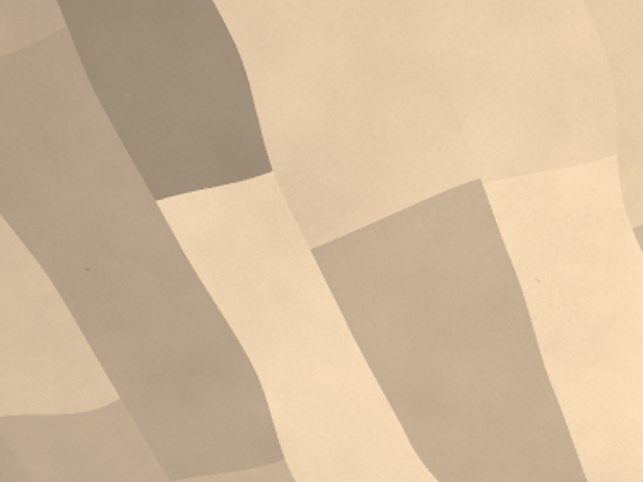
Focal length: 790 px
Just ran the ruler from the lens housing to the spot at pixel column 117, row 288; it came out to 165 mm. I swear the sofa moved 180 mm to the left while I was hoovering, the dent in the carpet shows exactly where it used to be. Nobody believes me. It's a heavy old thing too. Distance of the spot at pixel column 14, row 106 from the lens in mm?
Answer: 156
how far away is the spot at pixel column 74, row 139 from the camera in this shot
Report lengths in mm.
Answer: 156
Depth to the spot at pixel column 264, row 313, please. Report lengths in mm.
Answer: 162
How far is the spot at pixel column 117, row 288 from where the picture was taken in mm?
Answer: 165
